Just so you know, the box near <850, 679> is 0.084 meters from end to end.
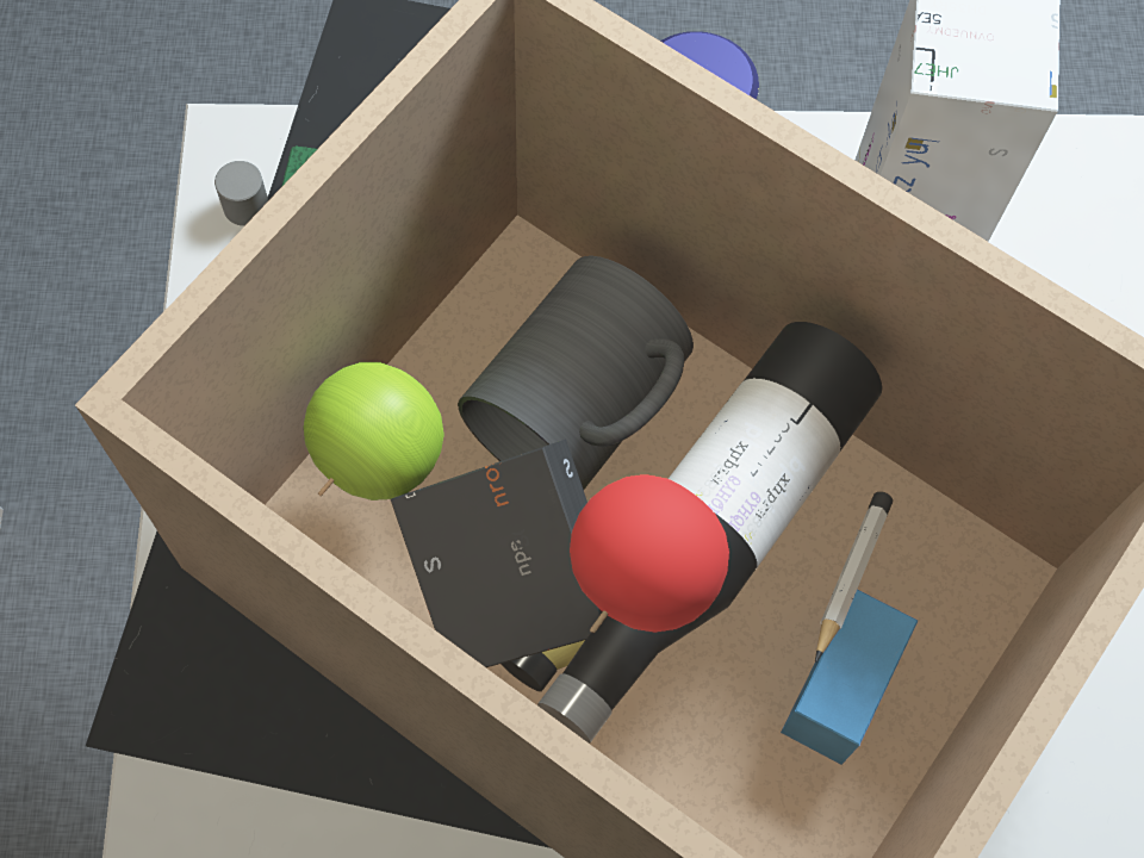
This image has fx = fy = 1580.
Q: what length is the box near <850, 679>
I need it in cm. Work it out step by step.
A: Physical span ≈ 8.4 cm (from the question)
Answer: 8.4 cm
